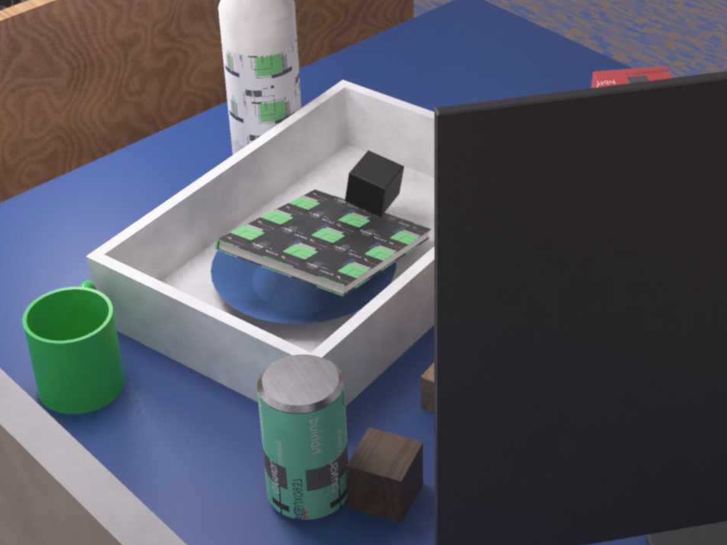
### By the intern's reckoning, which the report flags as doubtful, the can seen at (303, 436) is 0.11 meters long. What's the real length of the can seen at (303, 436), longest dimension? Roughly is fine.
0.13 meters.

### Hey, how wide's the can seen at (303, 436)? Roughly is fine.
0.06 meters.

